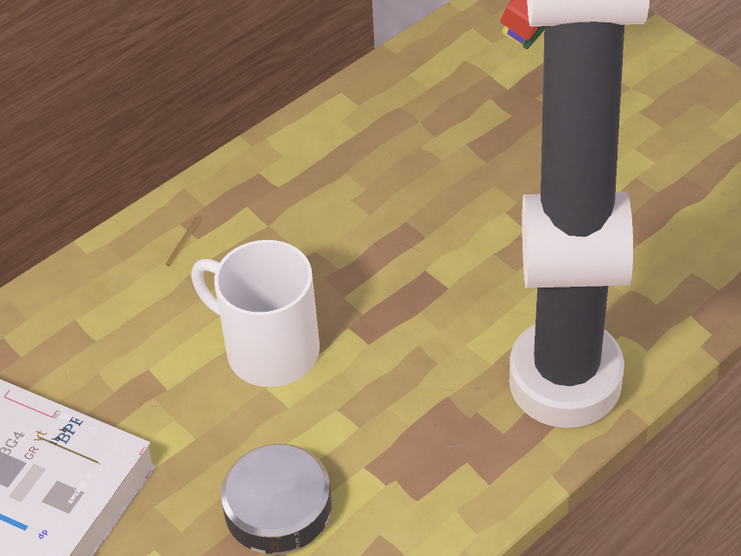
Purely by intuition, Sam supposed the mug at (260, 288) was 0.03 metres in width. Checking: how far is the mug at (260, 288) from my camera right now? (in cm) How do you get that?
Actual size ≈ 8.0 cm
Edges: (223, 329), (314, 297)
Size in pixels = sqrt((314 - 223)^2 + (329 - 297)^2) = 96 px
Focal length ≈ 1670 px
Distance = focal length * actual size / size in pixels = 1670 * 8.0 / 96 = 139.2 cm
